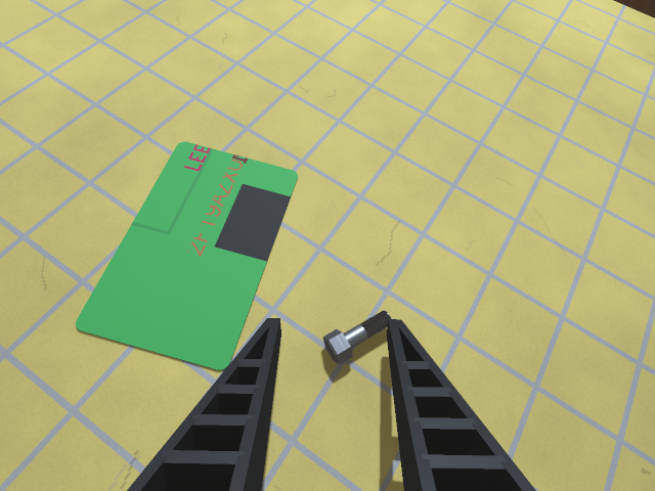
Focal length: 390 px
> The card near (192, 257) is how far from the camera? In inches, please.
5.8 in.
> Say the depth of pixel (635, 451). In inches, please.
5.2 in.
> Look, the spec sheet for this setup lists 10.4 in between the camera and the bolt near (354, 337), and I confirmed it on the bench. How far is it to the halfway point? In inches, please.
5.2 in.
